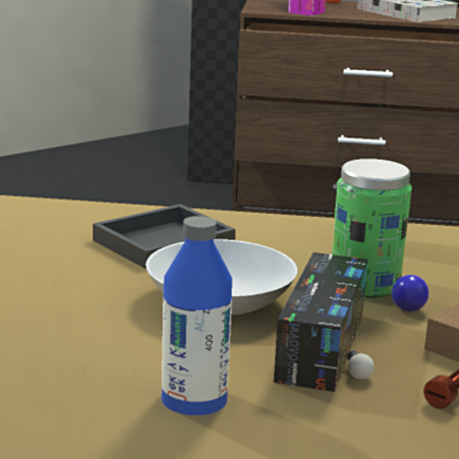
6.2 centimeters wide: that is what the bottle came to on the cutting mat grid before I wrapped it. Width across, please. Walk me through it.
Real span = 6.2 cm (given)
Answer: 6.2 cm
